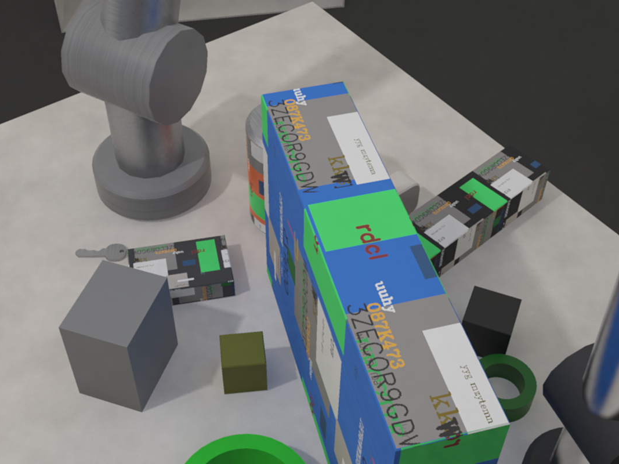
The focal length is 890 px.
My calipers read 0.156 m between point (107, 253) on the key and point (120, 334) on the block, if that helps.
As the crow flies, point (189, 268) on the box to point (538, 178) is 0.287 m.
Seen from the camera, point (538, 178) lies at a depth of 0.715 m.
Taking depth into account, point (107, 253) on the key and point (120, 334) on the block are 0.156 m apart.
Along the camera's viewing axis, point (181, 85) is 0.657 m out.
